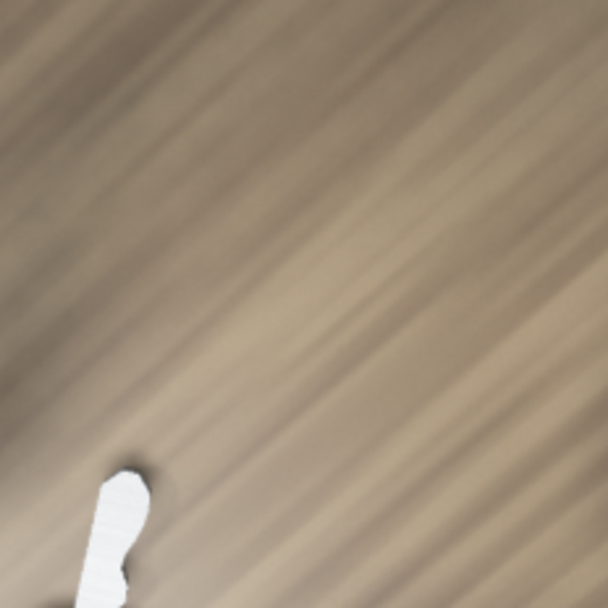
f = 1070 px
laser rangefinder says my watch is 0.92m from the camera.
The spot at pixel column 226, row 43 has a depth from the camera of 0.159m.
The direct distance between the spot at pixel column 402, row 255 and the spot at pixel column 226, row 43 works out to 0.042m.
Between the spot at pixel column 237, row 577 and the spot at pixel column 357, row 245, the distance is 0.057m.
